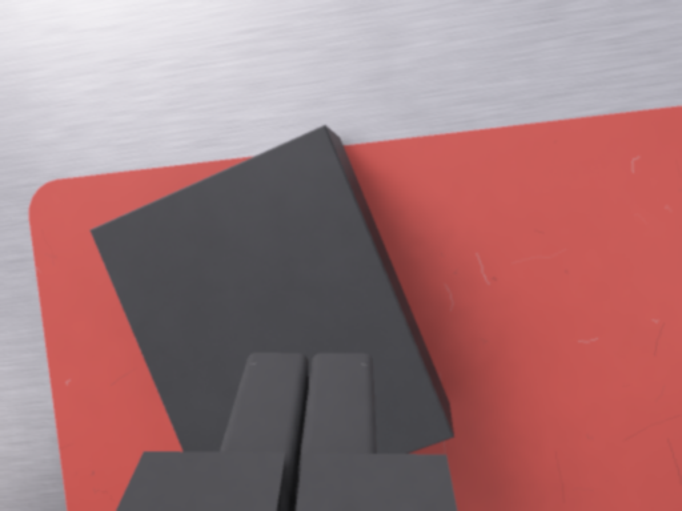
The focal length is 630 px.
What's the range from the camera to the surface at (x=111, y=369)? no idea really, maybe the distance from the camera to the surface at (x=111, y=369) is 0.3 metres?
0.309 metres
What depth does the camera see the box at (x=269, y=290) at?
0.25 metres
